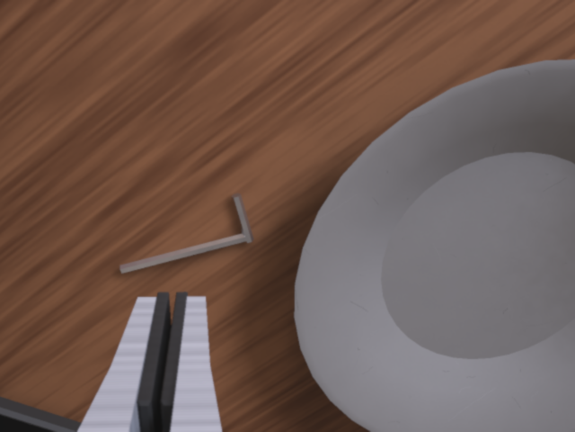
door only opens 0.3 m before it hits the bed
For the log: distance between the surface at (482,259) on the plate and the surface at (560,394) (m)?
Approximately 0.067 m.

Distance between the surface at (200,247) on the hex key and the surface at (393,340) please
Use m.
Approximately 0.082 m.

